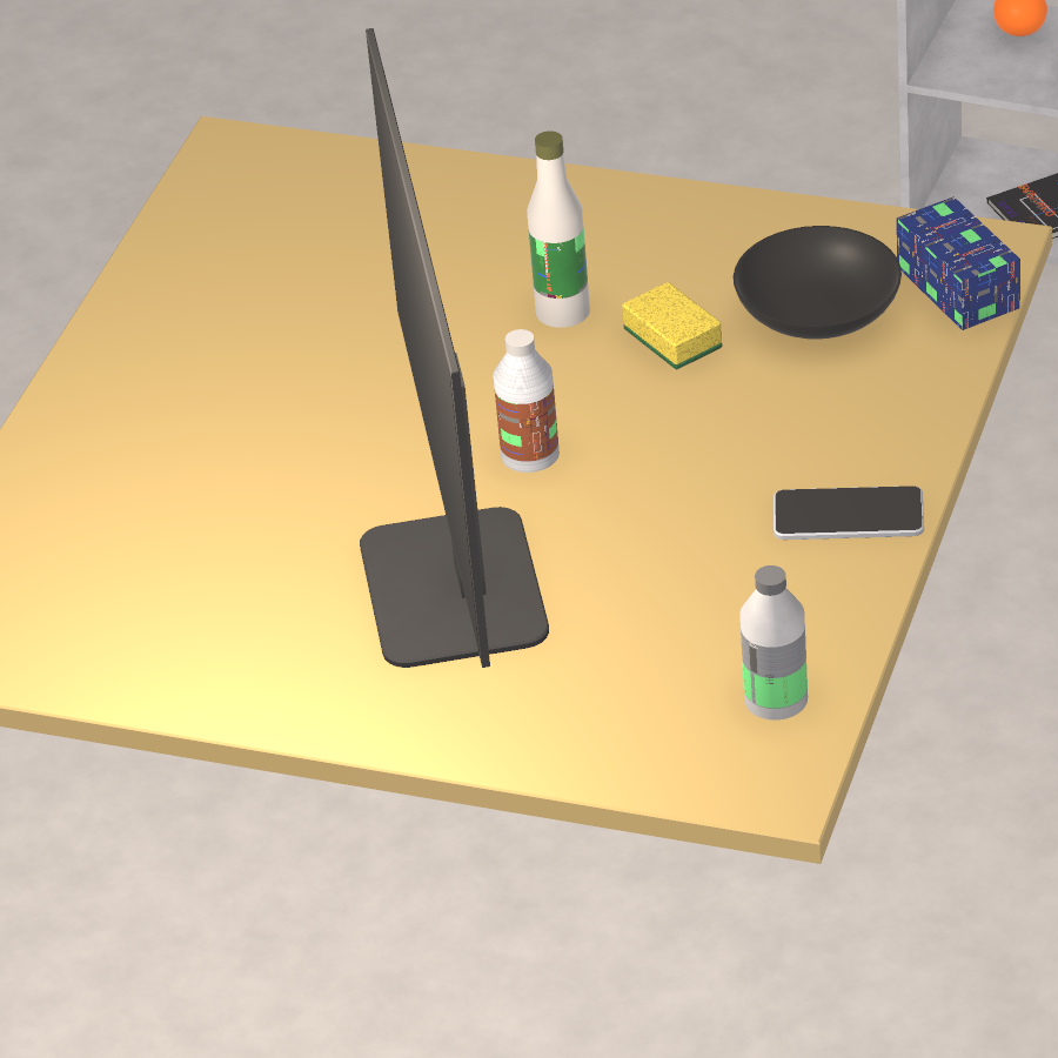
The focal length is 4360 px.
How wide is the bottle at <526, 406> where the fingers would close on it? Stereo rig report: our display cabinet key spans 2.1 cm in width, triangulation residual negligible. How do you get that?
Depth: about 455.0 cm
Edges: (496, 403), (554, 398)
Apparent span = sqrt((554 - 496)^2 + (403 - 398)^2) = 58 px
Actual span = depth * apparent span / focal length = 455.0 * 58 / 4360 = 6.1 cm
